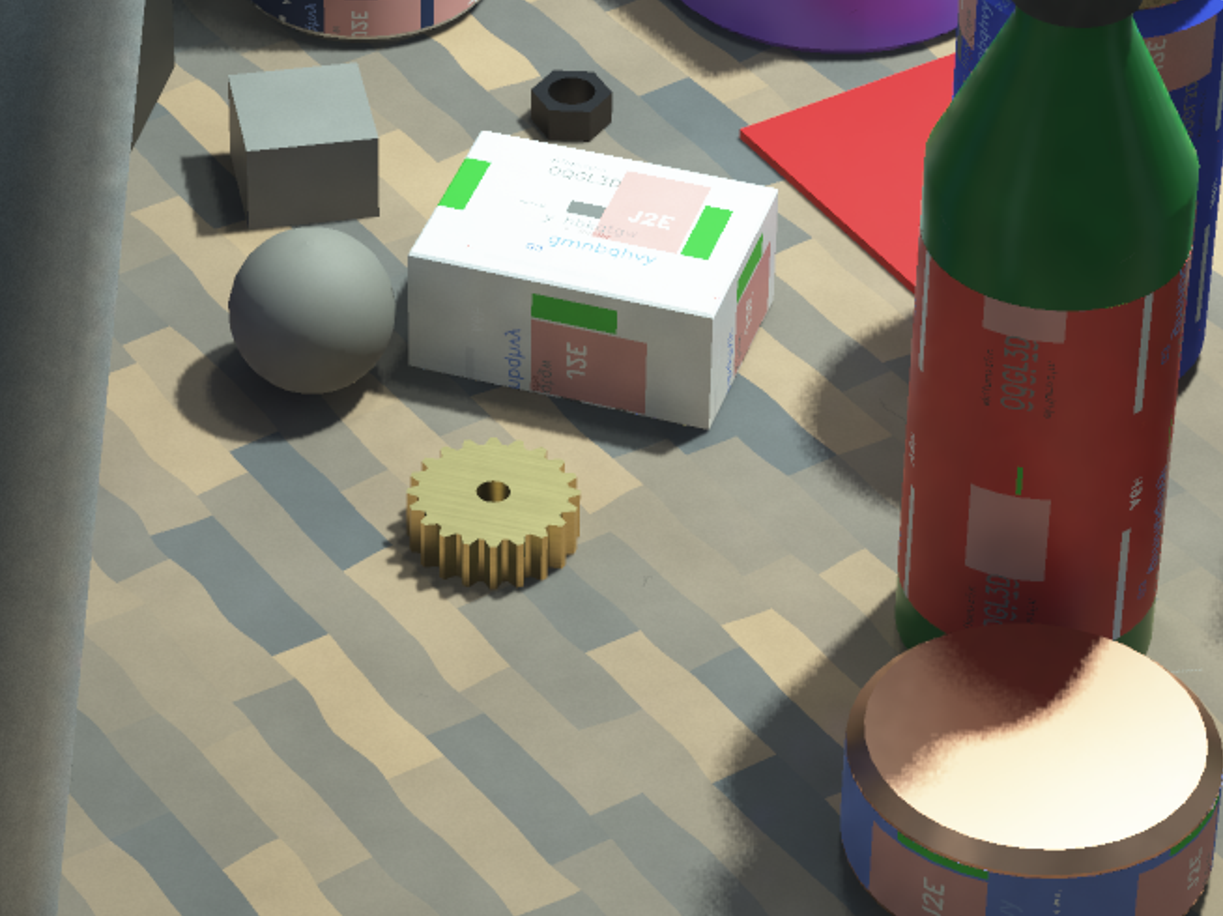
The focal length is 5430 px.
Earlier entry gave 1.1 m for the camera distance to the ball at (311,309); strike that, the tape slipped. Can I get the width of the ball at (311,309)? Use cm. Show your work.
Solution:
Depth ≈ 137.9 cm
Edges: (229, 310), (393, 310)
Apparent span = 393 − 229 = 164 px
Physical span = depth × apparent span / focal length = 137.9 × 164 / 5430 = 4.2 cm
